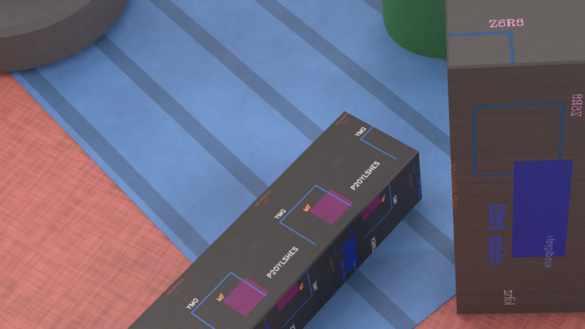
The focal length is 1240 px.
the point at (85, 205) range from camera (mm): 646
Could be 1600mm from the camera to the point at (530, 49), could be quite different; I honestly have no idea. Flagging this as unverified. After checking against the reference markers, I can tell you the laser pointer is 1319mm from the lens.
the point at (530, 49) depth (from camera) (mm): 447
